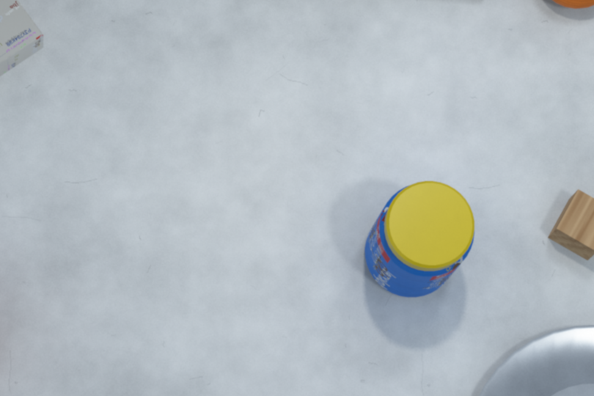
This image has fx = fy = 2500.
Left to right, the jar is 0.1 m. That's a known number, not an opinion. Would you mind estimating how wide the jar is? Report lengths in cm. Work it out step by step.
True size = 10.0 cm (from the question)
Answer: 10.0 cm
